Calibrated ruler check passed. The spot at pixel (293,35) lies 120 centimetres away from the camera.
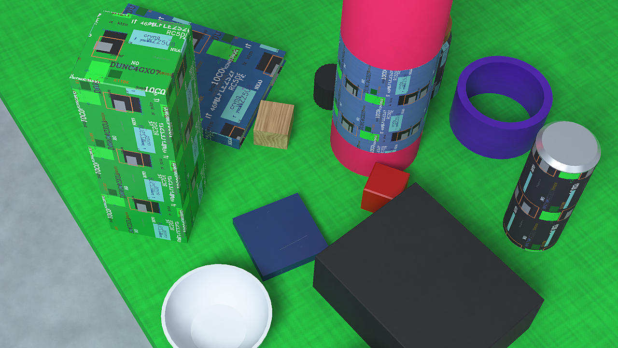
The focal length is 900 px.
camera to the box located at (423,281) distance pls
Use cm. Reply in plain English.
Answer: The camera is separated from the box located at (423,281) by 91.8 centimetres.
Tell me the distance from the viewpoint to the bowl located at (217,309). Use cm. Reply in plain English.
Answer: Along the camera's viewing axis, the bowl located at (217,309) is 96.2 centimetres out.
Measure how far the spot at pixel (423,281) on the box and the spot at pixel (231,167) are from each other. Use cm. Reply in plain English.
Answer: Going straight from the spot at pixel (423,281) on the box to the spot at pixel (231,167) covers 28.6 centimetres.
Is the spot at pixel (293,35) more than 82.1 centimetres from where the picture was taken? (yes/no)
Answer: yes
